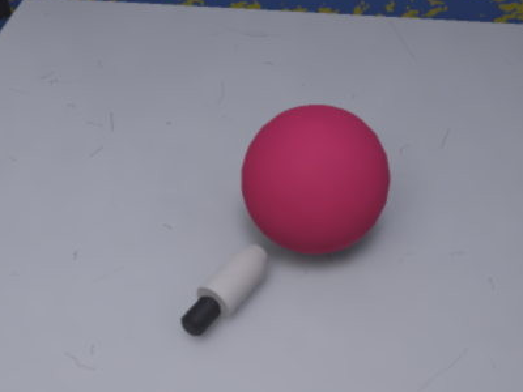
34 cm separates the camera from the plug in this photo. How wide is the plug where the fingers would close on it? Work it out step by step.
Depth = 34.0 cm (as stated)
Endpoints: (210, 277), (239, 303)
Size in pixels = √((239 − 210)² + (303 − 277)²) = 39 px
Focal length ≈ 670 px
True size = depth × size in pixels ÷ focal length = 34.0 × 39 ÷ 670 = 2.0 cm
